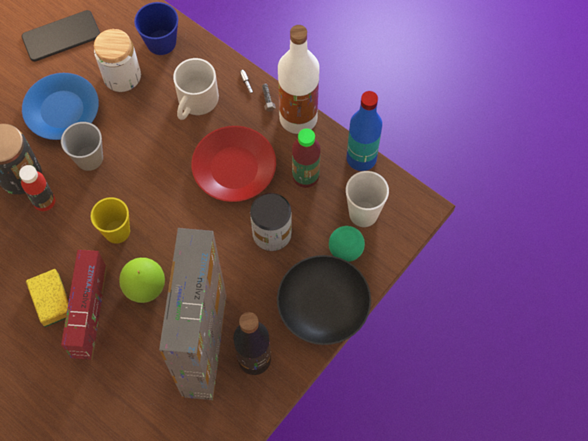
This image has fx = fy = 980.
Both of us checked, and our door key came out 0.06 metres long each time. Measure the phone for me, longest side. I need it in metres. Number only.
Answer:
0.15
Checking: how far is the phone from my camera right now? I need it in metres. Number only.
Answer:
2.03
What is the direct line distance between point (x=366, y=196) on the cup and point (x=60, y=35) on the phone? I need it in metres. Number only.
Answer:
0.73
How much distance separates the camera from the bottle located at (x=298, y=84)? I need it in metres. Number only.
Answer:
1.78
